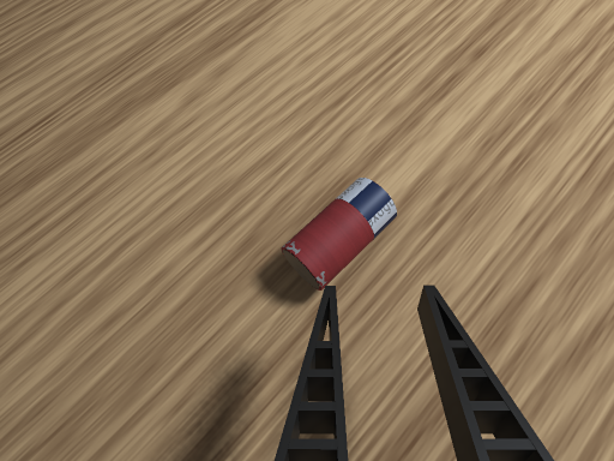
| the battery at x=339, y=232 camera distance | 161 millimetres |
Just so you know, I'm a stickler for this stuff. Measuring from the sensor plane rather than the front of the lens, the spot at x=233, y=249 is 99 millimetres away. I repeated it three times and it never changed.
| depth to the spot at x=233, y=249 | 99 millimetres |
